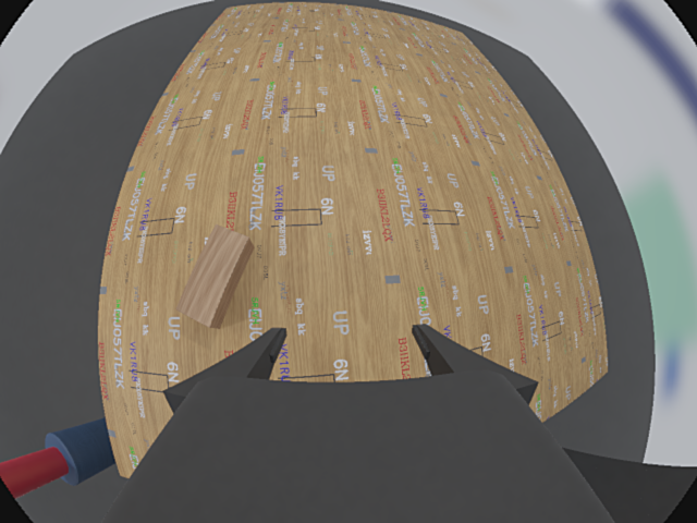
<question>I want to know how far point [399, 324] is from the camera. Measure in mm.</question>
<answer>283</answer>
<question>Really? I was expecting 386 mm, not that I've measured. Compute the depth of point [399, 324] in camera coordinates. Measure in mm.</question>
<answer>283</answer>
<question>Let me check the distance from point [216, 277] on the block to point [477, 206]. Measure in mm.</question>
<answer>371</answer>
